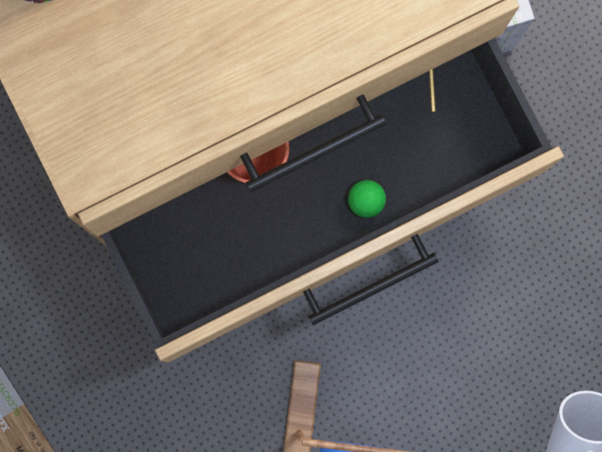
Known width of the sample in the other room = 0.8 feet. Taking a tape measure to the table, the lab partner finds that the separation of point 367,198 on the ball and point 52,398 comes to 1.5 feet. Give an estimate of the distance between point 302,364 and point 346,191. 0.8 feet
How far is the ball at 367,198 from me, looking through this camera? 6.2 feet
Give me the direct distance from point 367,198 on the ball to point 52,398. 1.5 feet
